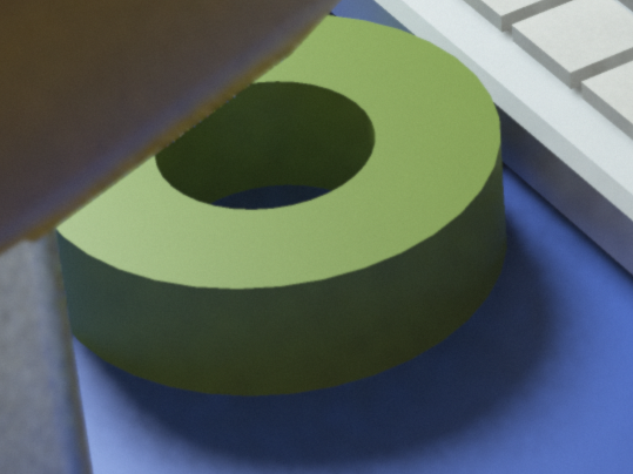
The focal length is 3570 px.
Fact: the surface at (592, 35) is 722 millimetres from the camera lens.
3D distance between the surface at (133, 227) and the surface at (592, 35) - 108 millimetres
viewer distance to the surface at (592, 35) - 722 millimetres
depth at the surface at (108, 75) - 337 millimetres
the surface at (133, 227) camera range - 678 millimetres
